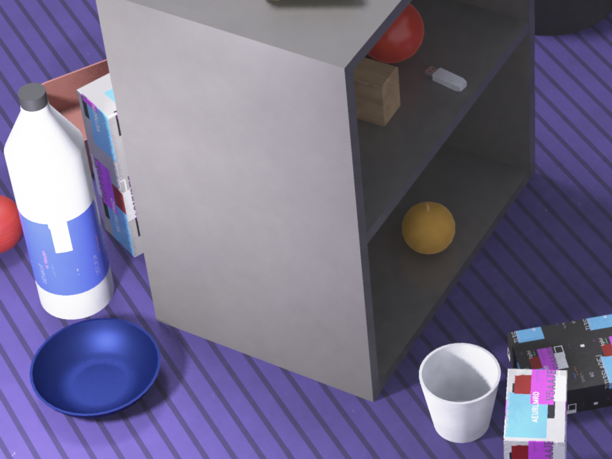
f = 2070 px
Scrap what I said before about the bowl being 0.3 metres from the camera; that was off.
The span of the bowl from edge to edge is 0.15 metres.
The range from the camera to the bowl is 2.35 metres.
